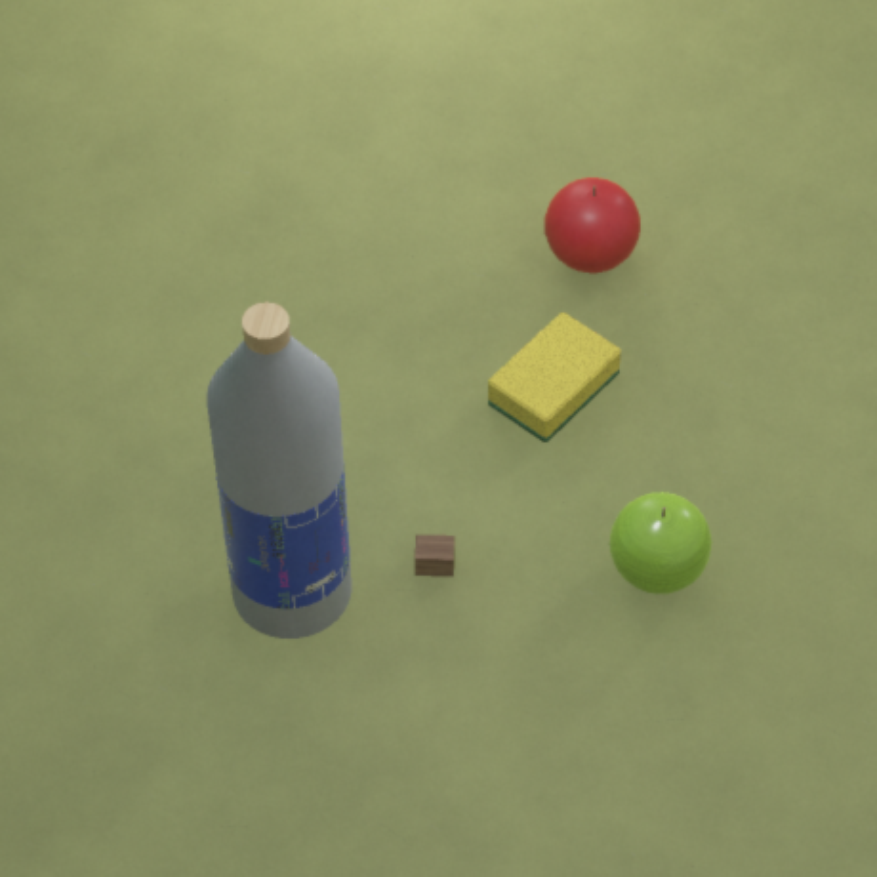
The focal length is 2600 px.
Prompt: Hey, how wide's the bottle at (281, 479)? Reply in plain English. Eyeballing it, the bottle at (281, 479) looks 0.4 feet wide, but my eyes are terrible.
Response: For the bottle at (281, 479), the width is 0.3 feet.

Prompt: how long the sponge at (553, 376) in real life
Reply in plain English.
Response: Along its longest axis, the sponge at (553, 376) measures 0.3 feet.

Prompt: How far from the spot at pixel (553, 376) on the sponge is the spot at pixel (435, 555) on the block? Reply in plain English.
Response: Measured point to point, the spot at pixel (435, 555) on the block and the spot at pixel (553, 376) on the sponge are 0.6 feet apart.

